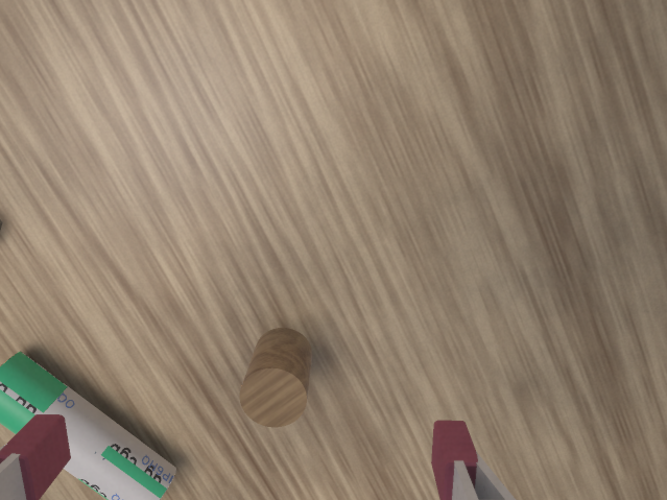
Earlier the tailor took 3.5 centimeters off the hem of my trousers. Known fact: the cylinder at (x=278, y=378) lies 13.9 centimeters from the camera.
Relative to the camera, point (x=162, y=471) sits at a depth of 16.6 centimeters.
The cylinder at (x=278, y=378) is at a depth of 13.9 centimeters.
